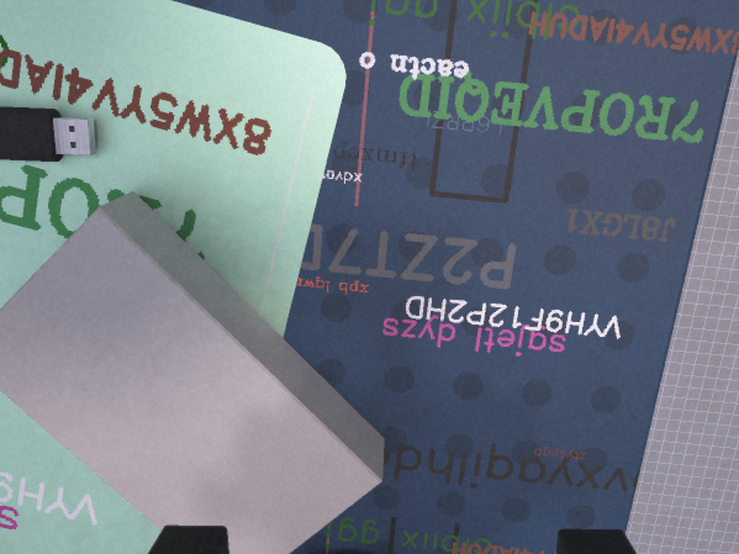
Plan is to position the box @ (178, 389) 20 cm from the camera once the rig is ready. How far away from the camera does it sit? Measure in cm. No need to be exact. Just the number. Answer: 23
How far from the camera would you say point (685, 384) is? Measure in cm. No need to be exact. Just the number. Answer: 126
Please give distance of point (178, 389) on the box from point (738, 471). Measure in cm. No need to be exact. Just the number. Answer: 137
